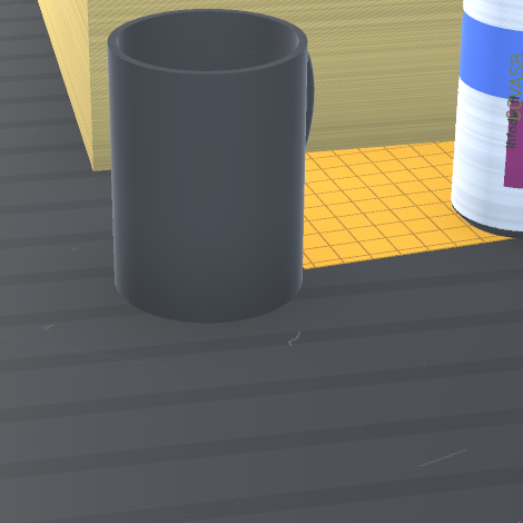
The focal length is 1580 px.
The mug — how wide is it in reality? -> ~2.6 inches.
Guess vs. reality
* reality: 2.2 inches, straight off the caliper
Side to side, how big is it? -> 2.2 inches.
